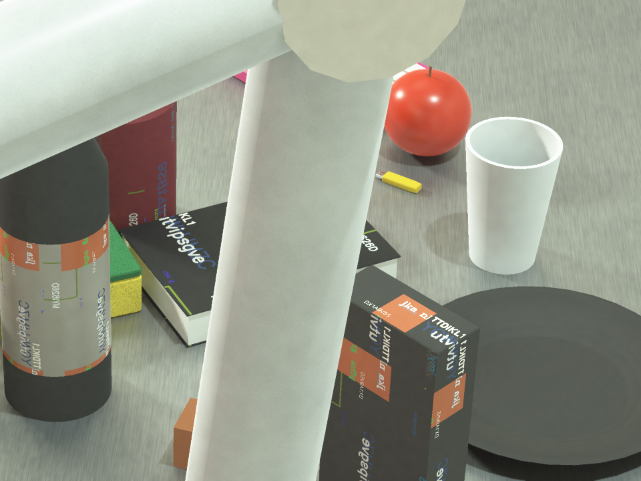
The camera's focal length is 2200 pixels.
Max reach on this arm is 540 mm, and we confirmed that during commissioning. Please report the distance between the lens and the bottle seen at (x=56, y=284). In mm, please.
around 1465 mm
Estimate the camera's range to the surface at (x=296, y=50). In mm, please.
around 867 mm
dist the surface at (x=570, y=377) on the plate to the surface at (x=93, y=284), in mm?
around 358 mm
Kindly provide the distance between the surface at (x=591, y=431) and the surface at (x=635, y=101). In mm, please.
around 467 mm
